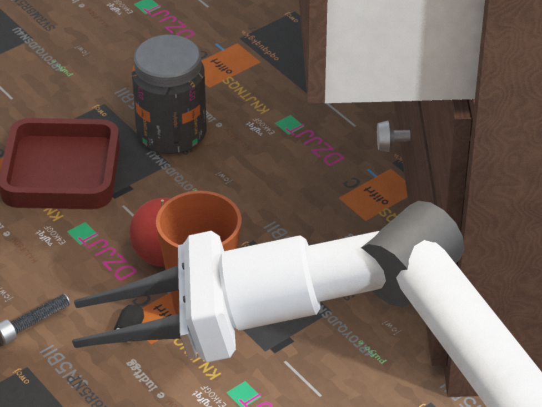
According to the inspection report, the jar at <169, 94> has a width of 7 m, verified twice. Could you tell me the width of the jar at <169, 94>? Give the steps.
7 m can't be right, so I'll go by the picture.
Depth ≈ 158.3 cm
Endpoints: (133, 95), (205, 92)
Span in the image = sqrt((205 - 133)^2 + (95 - 92)^2) = 72 px
Focal length ≈ 1730 px
True span = depth * span in the image / focal length = 158.3 * 72 / 1730 = 6.6 cm
